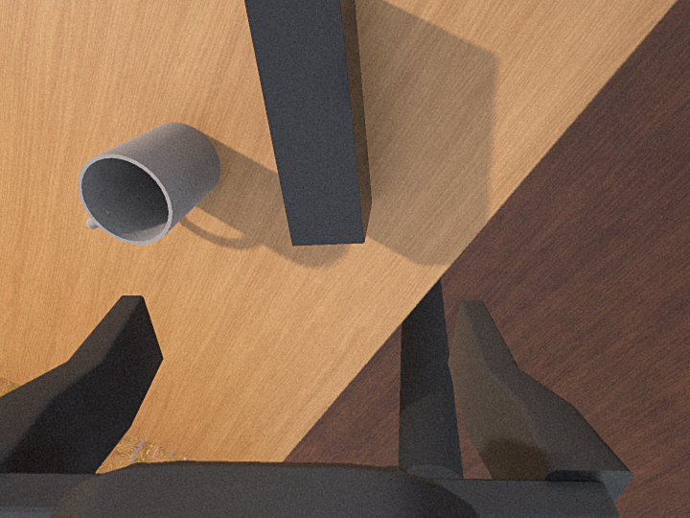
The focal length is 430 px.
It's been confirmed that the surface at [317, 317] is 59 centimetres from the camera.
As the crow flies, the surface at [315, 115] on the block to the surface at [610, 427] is 212 centimetres.
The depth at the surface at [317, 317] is 59 centimetres.
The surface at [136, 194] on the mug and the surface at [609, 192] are 140 centimetres apart.
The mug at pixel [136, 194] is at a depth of 47 centimetres.
